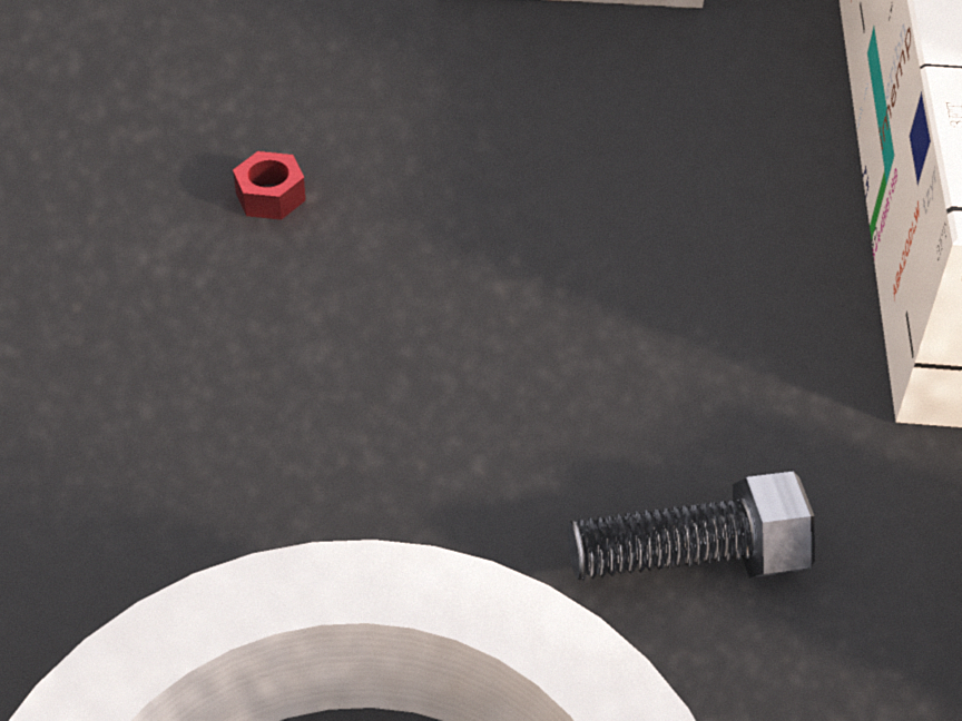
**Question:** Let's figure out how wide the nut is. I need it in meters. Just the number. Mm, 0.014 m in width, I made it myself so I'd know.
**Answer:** 0.014

